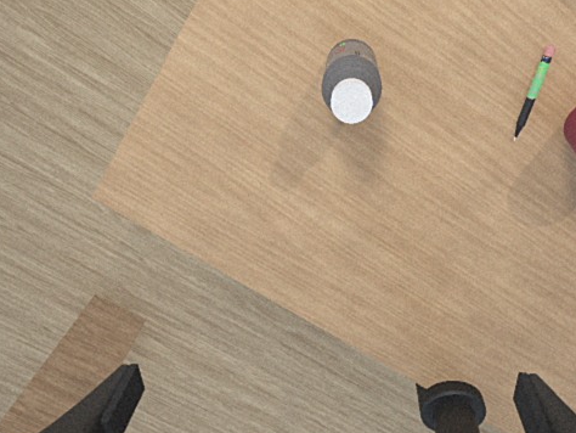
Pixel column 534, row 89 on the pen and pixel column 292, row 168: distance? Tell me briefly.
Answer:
It comes to 25.4 cm.
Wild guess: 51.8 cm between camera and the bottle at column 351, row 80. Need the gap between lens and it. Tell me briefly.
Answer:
About 32.9 cm from the camera.
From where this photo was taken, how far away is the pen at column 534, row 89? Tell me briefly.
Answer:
About 42.4 cm from the camera.
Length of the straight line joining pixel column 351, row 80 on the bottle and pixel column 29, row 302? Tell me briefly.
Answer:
Around 186.8 cm.
